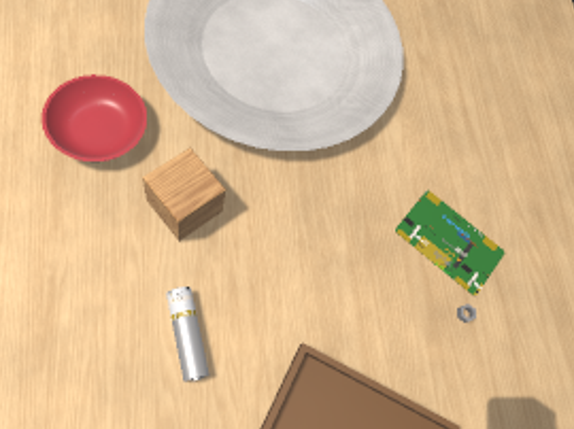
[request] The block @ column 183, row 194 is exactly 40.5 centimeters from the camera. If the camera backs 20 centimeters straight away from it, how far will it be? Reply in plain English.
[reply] That would be 60.5 centimeters.
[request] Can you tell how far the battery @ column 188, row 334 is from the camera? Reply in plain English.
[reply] The z-distance from the camera to the battery @ column 188, row 334 is 38.9 centimeters.
